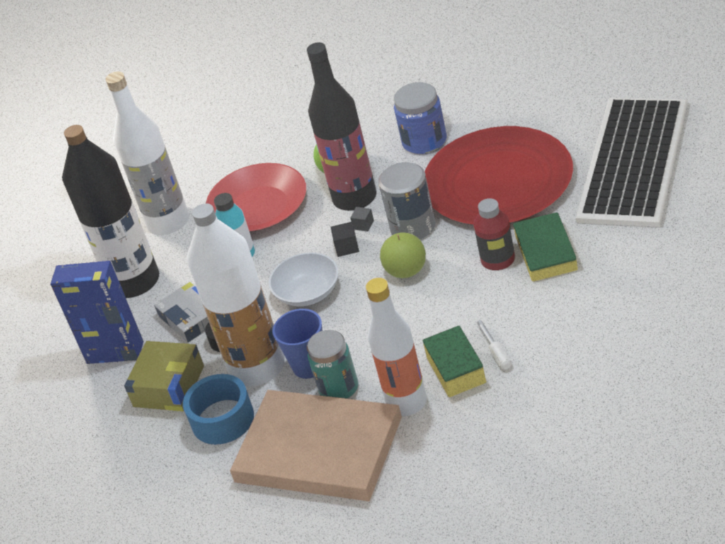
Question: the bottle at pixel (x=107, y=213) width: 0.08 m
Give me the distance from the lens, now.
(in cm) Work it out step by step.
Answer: Physical span = 8.0 cm (given)
Endpoints: (79, 221), (131, 199)
Apparent span = sqrt((131 - 79)^2 + (221 - 199)^2) = 56 px
Focal length ≈ 1560 px
Distance = focal length * physical span / apparent span = 1560 * 8.0 / 56 = 222.9 cm
